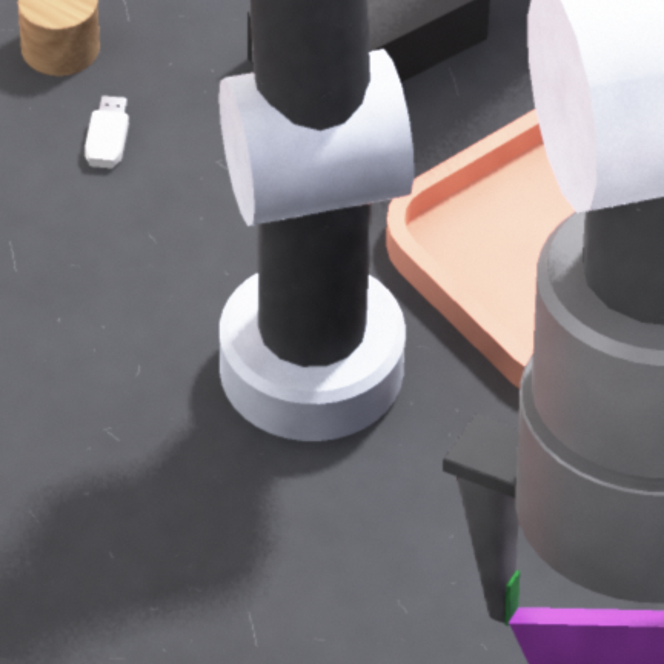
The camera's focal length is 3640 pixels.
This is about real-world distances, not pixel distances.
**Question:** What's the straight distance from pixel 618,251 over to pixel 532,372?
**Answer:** Roughly 6.7 cm.

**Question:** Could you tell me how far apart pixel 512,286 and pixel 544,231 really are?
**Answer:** Roughly 3.8 cm.

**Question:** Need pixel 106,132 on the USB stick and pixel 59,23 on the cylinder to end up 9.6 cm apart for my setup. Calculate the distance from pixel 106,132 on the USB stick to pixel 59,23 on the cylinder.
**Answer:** Roughly 5.9 cm.

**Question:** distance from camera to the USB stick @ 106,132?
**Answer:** Roughly 173.4 cm.

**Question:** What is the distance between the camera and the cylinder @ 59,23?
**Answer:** Roughly 174.5 cm.

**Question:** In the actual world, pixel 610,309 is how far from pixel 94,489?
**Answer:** Roughly 62.7 cm.

